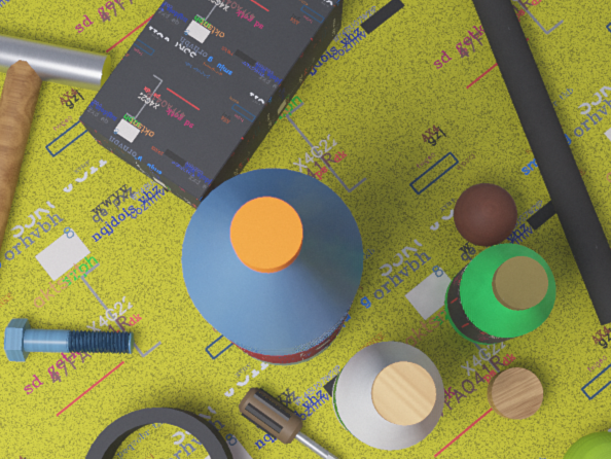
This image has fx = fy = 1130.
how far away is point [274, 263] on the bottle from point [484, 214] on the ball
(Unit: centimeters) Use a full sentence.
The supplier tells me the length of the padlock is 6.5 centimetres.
The Euclidean distance from point [484, 214] on the ball to point [274, 263] on the bottle measures 30.6 centimeters.

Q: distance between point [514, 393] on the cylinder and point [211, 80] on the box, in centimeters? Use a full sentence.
A straight line from point [514, 393] on the cylinder to point [211, 80] on the box would be 28.5 centimeters long.

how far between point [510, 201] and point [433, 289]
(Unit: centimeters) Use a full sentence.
Between point [510, 201] and point [433, 289], the distance is 8.1 centimeters.

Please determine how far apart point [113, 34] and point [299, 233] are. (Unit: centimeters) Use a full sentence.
Taking depth into account, point [113, 34] and point [299, 233] are 38.9 centimeters apart.

